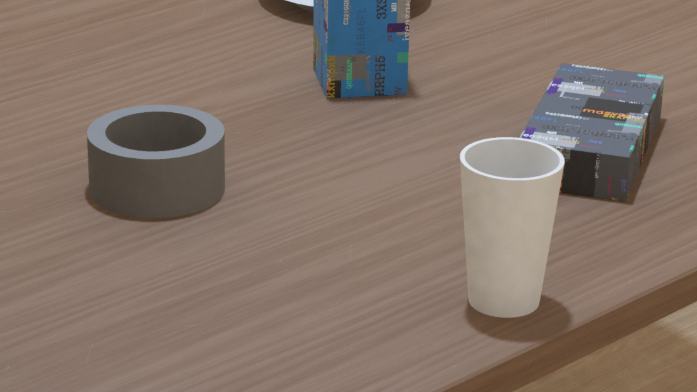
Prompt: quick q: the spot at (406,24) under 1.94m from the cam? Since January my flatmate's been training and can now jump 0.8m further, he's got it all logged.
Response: yes

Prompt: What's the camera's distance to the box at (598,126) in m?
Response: 1.53m

